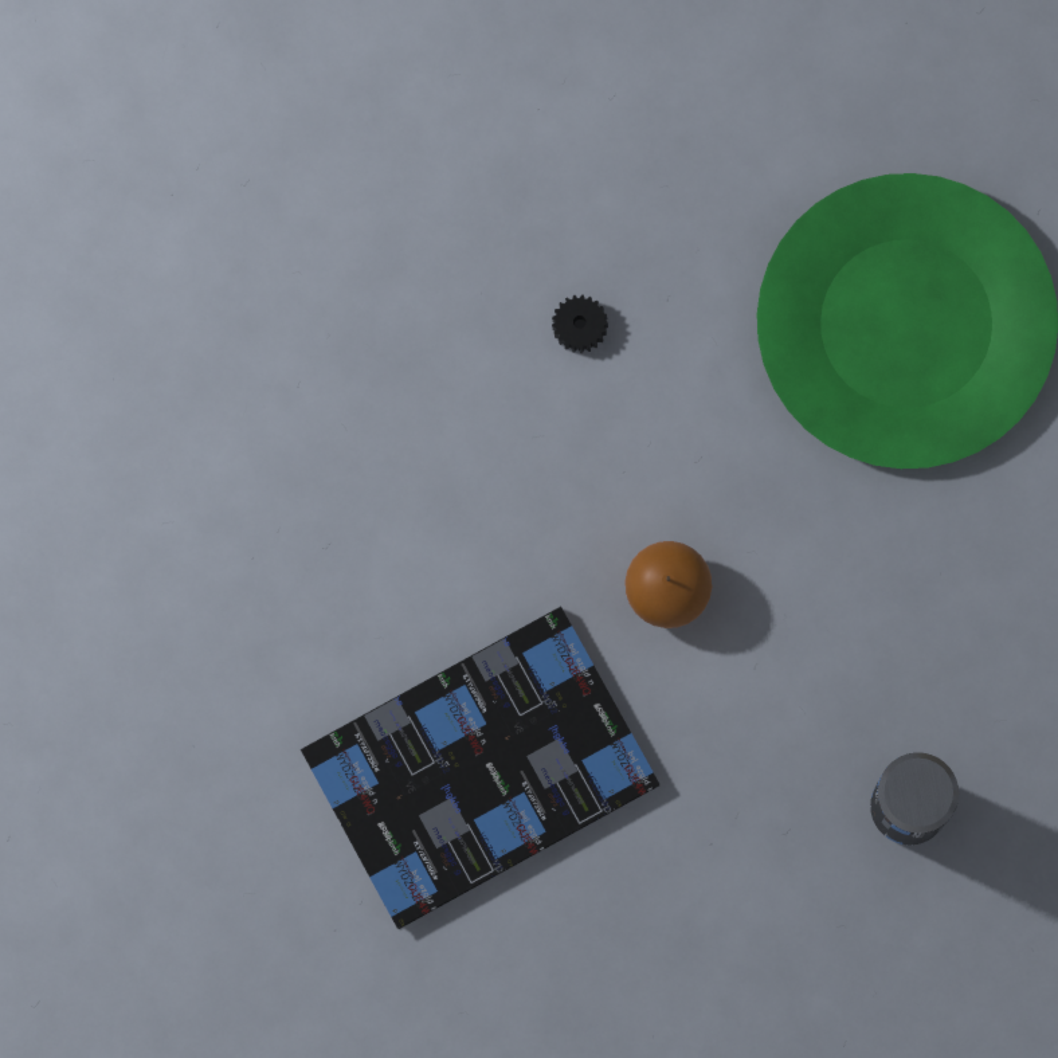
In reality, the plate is 0.21 m wide.
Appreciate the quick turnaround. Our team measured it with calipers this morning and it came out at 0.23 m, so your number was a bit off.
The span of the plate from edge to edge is 0.23 m.
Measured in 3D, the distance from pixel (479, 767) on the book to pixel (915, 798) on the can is 0.35 m.
